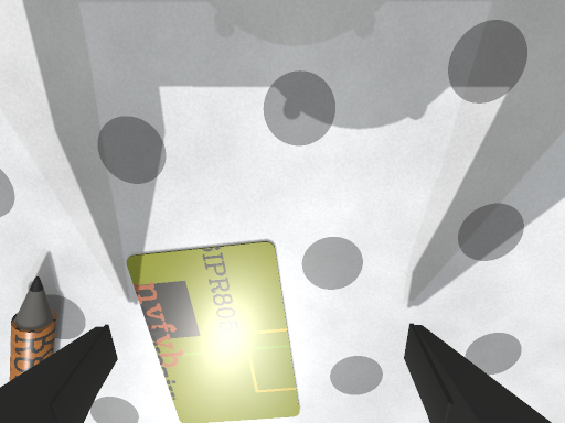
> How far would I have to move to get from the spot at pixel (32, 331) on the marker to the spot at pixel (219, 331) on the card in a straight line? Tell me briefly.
Estimated: 6.5 centimeters.
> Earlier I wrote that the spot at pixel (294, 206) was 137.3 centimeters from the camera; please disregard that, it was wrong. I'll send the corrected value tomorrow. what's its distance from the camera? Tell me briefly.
Its depth is about 11.2 centimeters.
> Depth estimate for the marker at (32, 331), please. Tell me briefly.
The depth is 11.8 centimeters.
